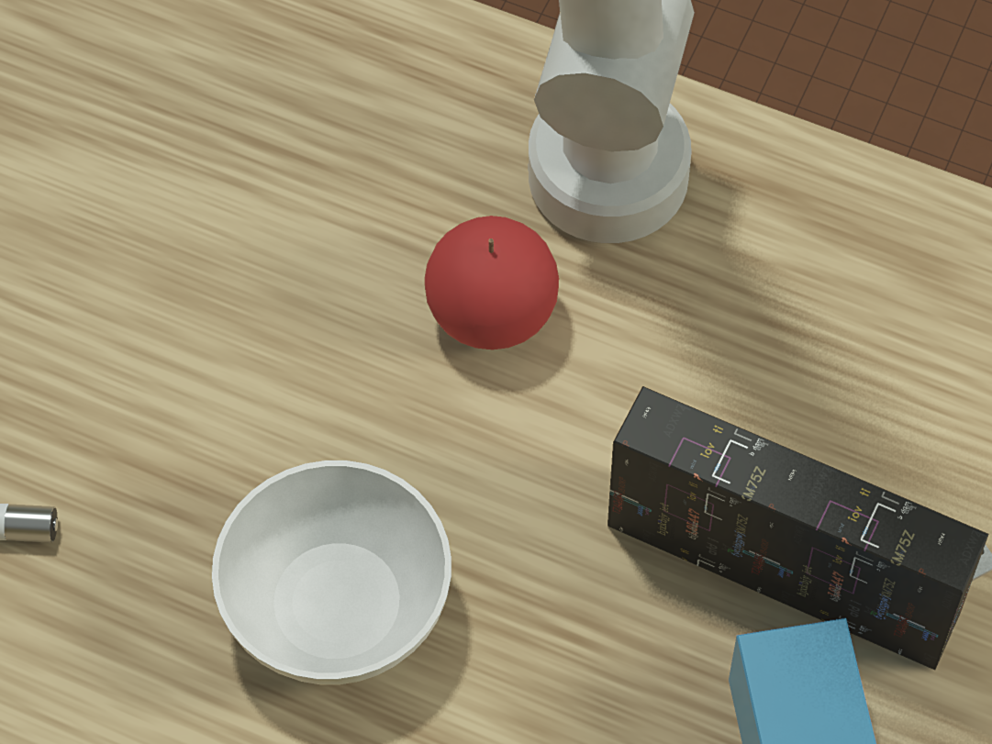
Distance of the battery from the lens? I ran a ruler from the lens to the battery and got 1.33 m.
1.33 m.

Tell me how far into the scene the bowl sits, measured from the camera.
1.33 m.

